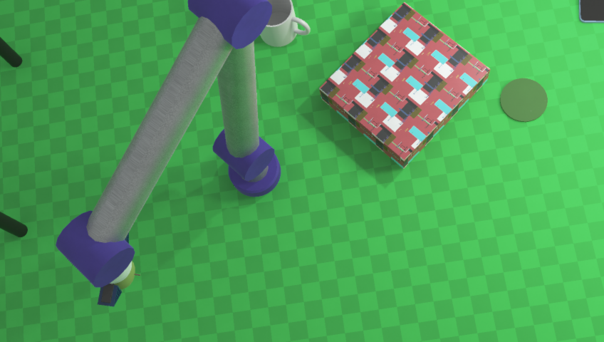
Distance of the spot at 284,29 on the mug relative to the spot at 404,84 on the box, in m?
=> 0.27 metres.
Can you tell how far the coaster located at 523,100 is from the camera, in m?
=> 1.64 metres.
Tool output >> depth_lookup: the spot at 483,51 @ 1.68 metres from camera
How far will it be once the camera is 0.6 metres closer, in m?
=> 1.08 metres.
